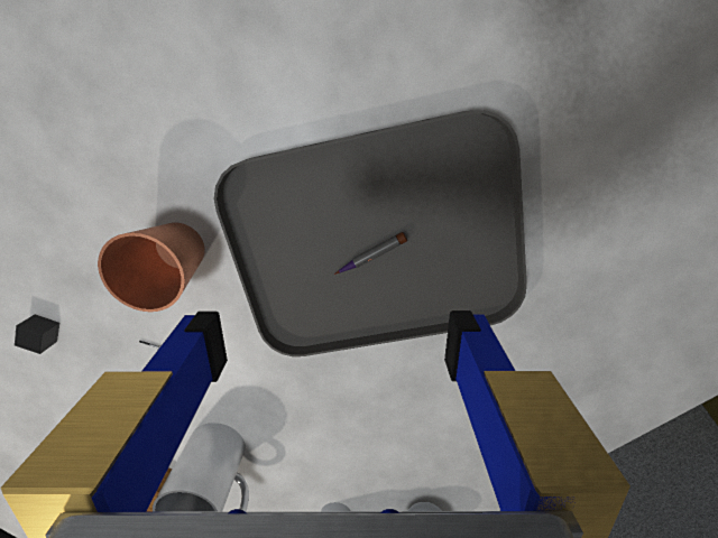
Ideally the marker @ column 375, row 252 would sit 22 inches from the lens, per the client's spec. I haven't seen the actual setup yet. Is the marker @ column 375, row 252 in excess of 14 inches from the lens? yes
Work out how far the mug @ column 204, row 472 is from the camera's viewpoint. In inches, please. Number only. 18
